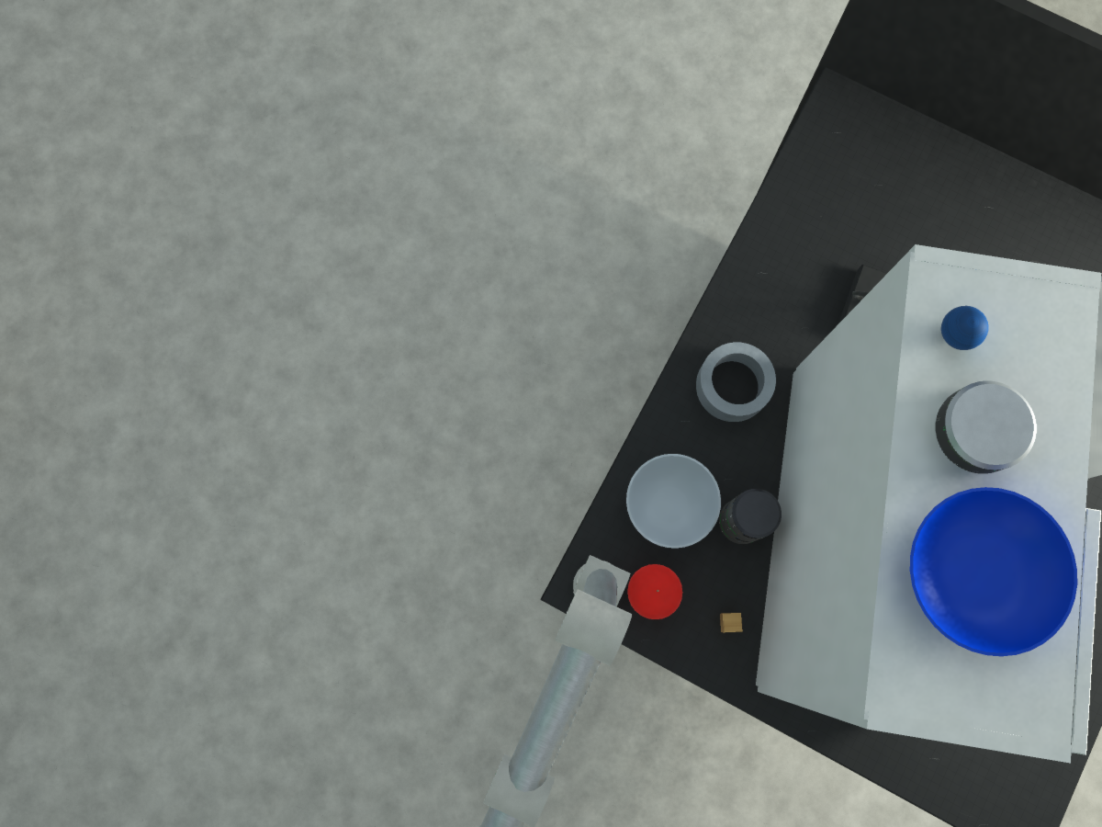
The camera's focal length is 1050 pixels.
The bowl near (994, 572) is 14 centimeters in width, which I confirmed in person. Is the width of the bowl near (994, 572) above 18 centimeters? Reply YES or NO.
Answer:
NO.
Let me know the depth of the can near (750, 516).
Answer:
131 centimeters.
